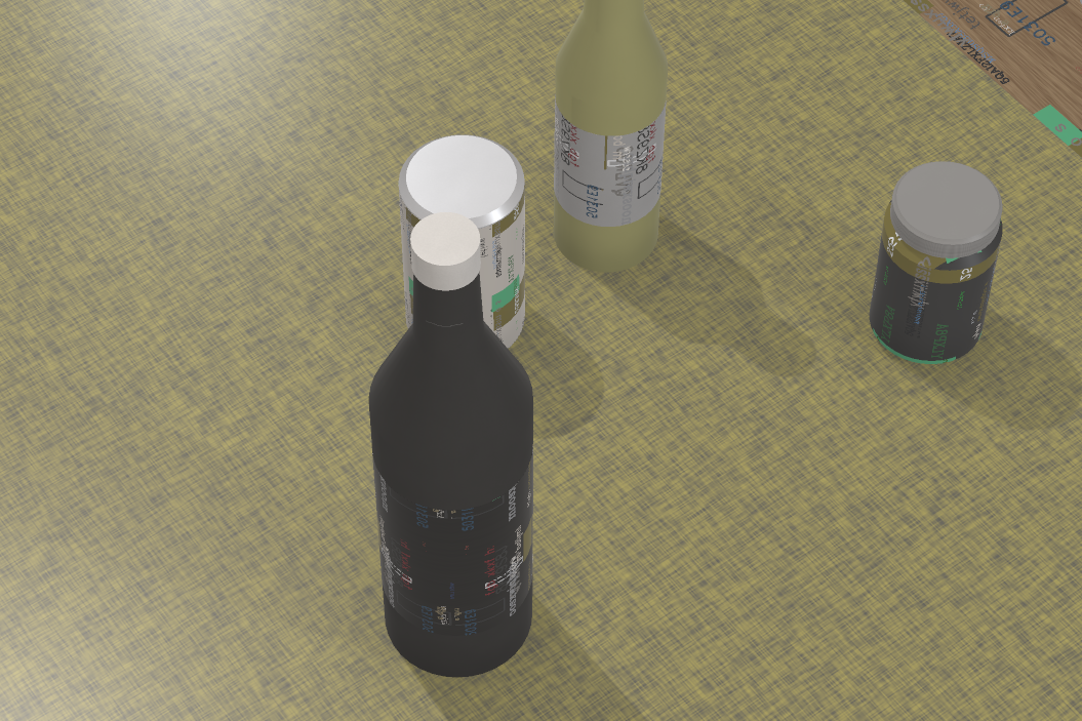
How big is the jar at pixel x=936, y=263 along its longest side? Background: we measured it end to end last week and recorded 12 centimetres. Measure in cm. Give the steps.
True span = 12.0 cm (as stated)
There's nothing to calculate: the length is 12.0 cm.
